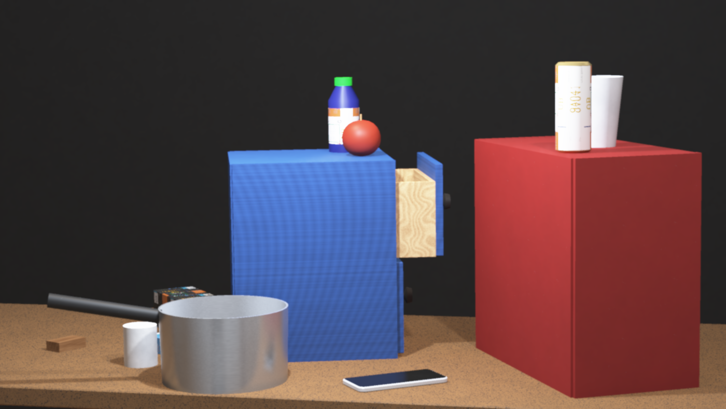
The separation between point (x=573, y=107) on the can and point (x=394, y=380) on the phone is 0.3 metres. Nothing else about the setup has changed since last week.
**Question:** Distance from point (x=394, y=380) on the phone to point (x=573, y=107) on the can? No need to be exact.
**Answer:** 0.3 metres, as you mentioned.

